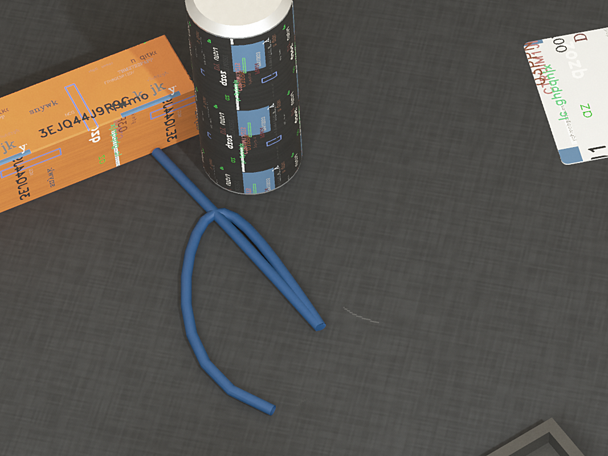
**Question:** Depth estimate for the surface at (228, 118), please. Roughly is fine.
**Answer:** 5 feet

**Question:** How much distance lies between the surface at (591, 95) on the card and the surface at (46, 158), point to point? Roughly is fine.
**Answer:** 1 foot

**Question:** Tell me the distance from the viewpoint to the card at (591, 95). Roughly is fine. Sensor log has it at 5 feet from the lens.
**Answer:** 5 feet

